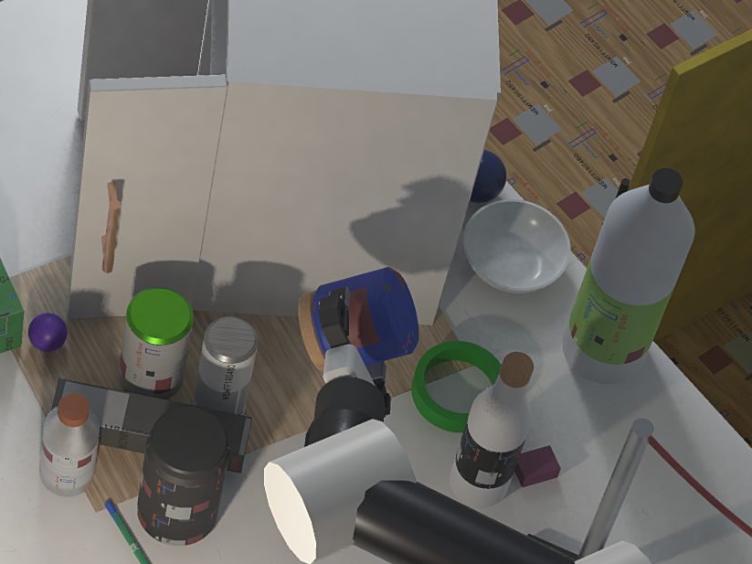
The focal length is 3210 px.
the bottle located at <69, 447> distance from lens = 3.09 metres
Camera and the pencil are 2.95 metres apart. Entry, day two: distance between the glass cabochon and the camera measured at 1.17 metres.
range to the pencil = 2.95 metres
